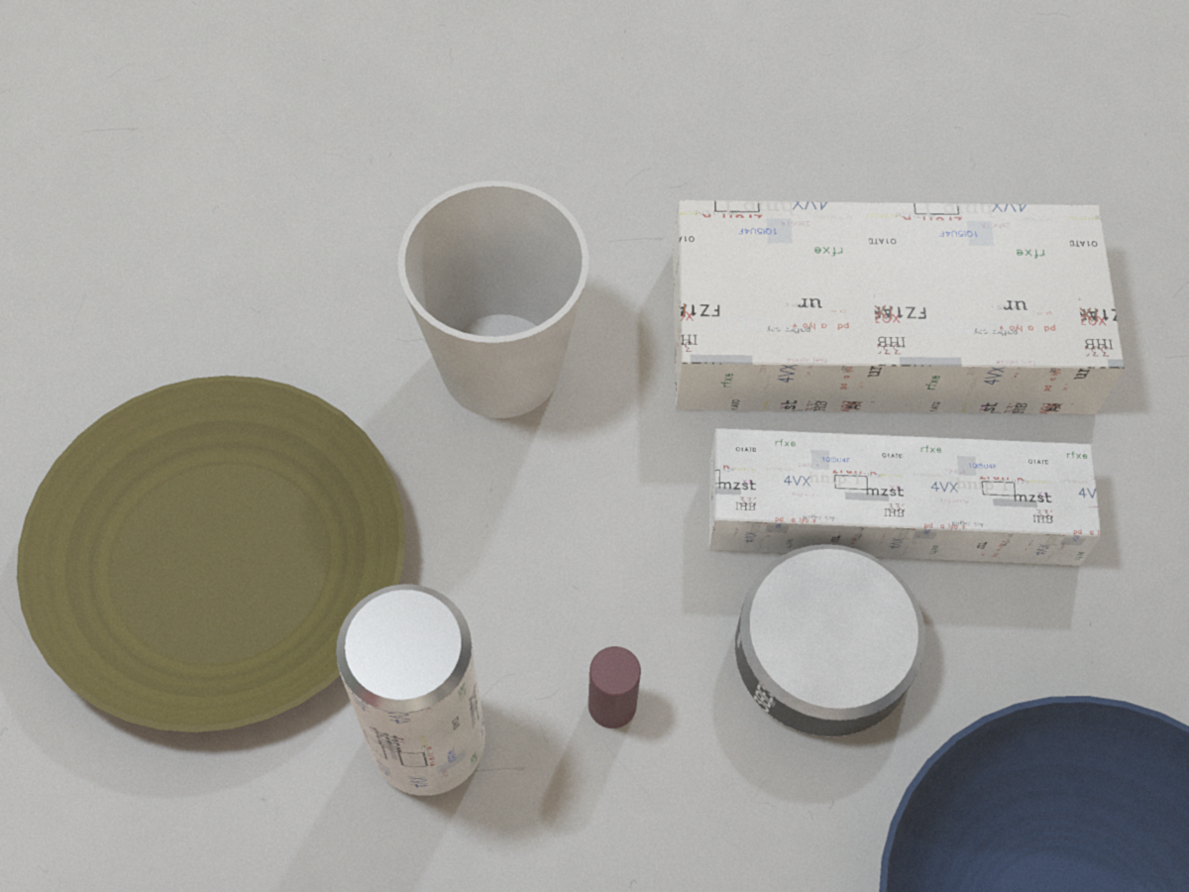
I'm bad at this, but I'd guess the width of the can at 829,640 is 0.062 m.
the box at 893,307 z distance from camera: 0.825 m
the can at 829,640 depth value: 0.764 m
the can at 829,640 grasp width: 0.084 m
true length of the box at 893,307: 0.217 m
